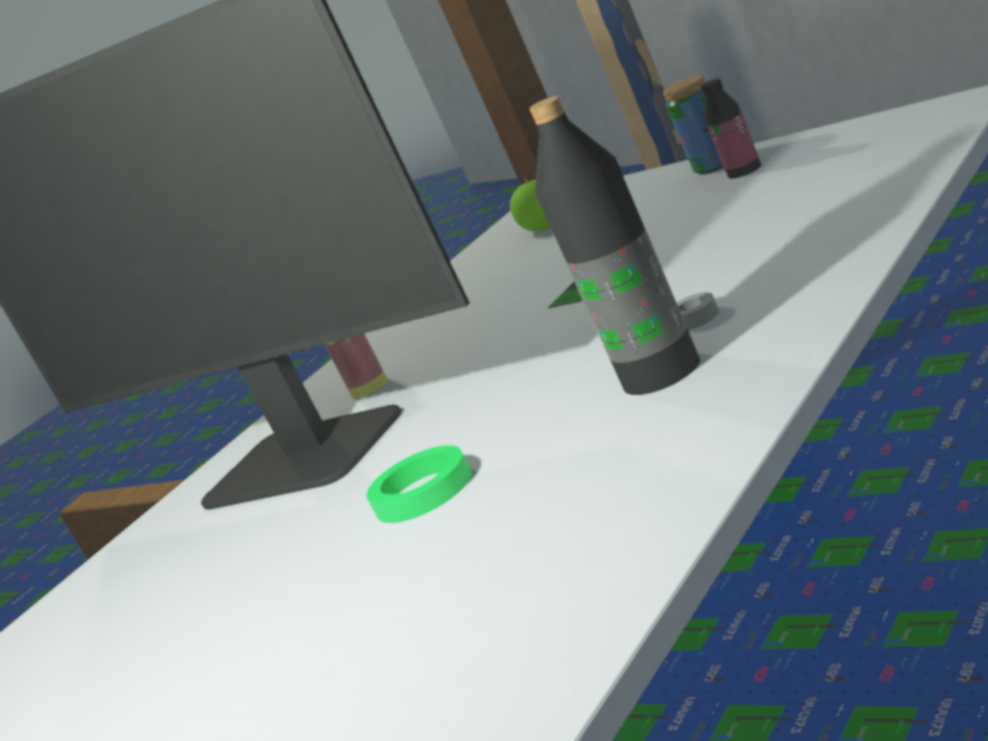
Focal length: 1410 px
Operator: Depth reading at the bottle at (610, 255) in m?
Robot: 1.4 m
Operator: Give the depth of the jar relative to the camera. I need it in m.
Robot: 2.1 m
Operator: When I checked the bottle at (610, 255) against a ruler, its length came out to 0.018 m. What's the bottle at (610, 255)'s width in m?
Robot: 0.09 m
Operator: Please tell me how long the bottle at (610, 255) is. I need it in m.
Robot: I think there's been a mix-up: it looks like 0.32 m, not 0.018 m.
